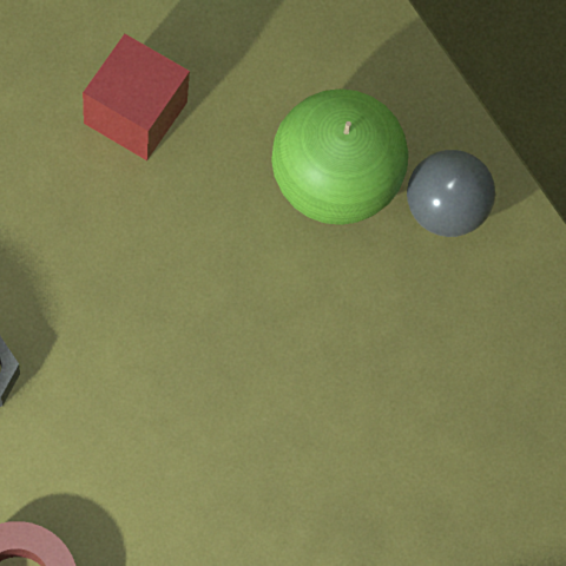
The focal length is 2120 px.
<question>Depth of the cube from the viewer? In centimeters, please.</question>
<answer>104.4 centimetres or so.</answer>
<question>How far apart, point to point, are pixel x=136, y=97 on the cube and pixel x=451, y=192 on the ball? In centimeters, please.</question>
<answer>Looks like 16 centimetres.</answer>
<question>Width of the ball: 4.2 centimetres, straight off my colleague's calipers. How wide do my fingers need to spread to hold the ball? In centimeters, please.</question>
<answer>According to the information above, 4.2 centimetres.</answer>
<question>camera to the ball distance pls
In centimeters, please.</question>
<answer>102.9 centimetres from the camera.</answer>
